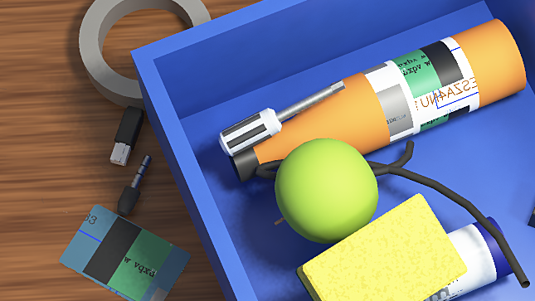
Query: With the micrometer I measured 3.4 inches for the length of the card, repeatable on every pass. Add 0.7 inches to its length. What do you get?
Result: 4.1 inches
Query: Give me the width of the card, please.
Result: Approx. 2.1 inches
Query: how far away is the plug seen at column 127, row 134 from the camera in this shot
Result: Approx. 45.2 inches
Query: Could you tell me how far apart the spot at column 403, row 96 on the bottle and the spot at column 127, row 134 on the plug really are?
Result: Approx. 8.6 inches
